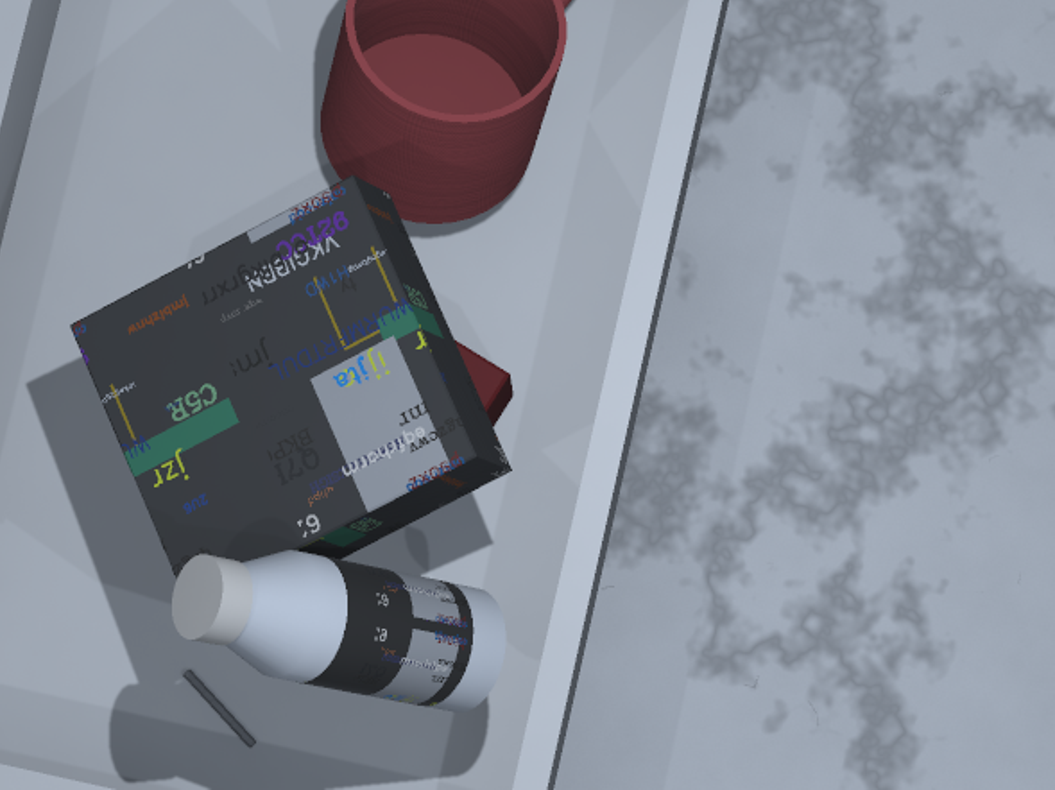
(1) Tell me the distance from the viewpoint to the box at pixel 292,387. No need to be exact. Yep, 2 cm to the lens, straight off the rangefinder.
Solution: Roughly 2 m. The 2 cm figure must have the wrong number or unit.
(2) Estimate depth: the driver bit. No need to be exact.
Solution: about 2.1 m
